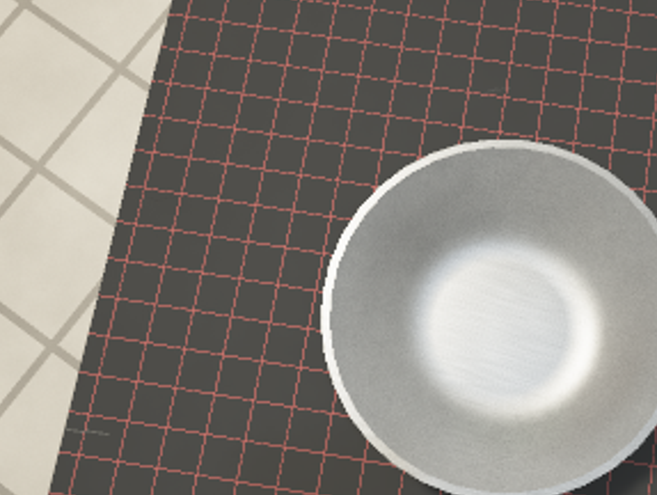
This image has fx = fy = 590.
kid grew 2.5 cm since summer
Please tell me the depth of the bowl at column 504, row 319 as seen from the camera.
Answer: 23.1 cm.
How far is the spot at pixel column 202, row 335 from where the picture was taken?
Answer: 26.2 cm.
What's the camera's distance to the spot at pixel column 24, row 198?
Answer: 30 cm.
